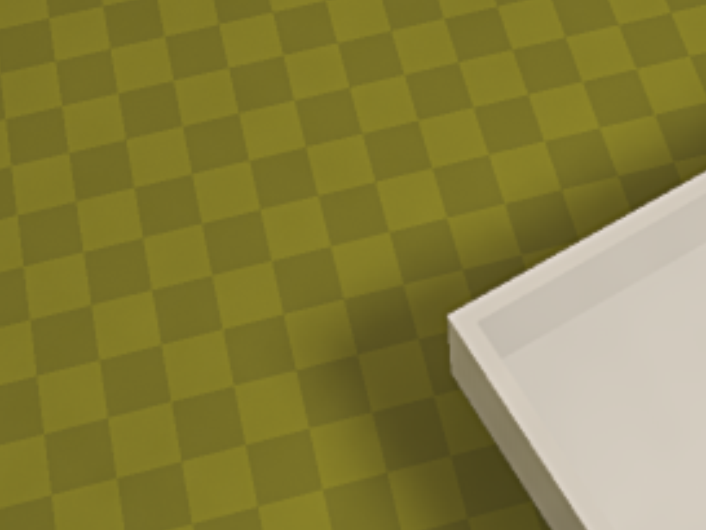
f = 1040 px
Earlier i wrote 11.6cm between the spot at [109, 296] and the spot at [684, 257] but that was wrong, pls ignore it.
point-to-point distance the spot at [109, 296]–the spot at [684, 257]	12.3cm
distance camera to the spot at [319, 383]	21.7cm
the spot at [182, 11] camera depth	26.4cm
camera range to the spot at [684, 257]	21.7cm
